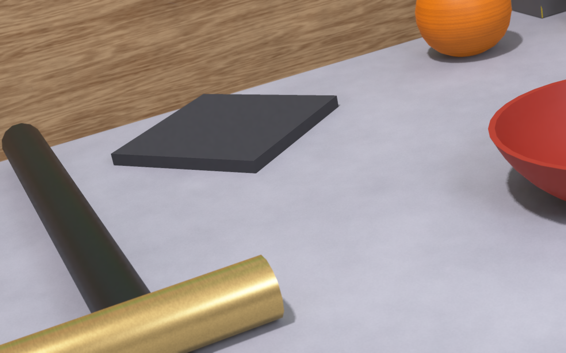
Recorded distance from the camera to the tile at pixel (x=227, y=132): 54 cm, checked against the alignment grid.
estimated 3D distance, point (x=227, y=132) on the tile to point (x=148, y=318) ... 20.6 cm
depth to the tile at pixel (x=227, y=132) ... 54 cm
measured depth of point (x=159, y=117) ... 60.4 cm
